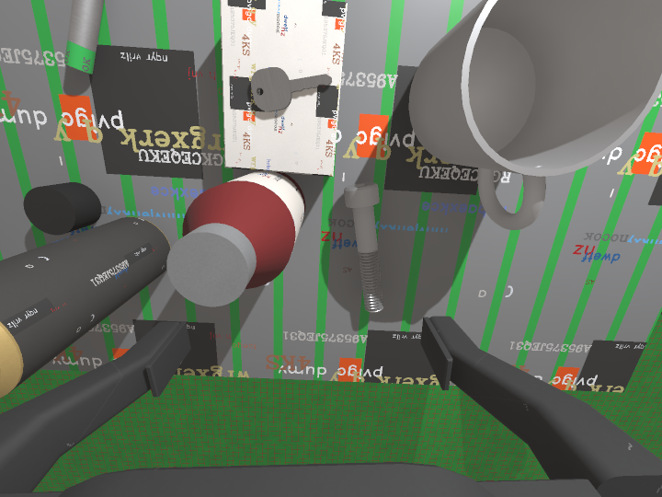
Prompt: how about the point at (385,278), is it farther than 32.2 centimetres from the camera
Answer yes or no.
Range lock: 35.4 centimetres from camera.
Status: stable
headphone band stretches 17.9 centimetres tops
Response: Yes.

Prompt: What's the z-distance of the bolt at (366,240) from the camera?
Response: Around 30.9 centimetres.

